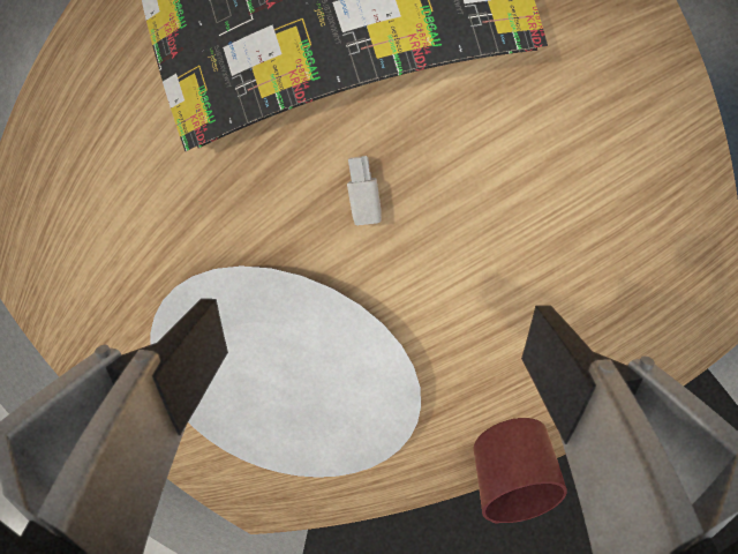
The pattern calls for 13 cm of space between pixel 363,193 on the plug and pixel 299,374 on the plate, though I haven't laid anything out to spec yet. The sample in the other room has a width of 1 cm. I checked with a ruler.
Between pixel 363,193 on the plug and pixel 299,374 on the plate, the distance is 16.7 cm.
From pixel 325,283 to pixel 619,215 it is 22.5 cm.
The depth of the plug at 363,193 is 21.2 cm.
